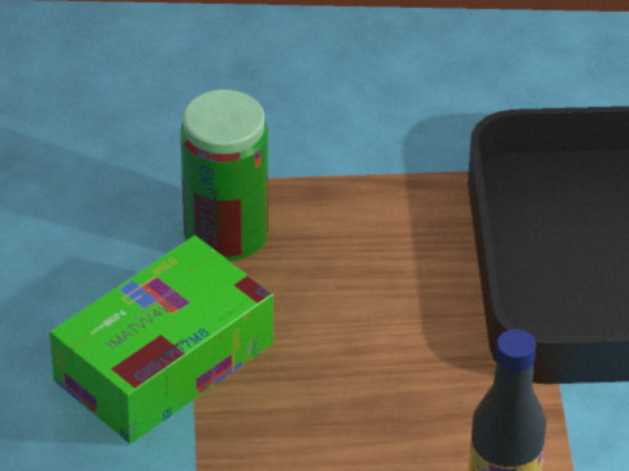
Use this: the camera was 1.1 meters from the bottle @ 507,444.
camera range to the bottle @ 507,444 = 1.1 meters
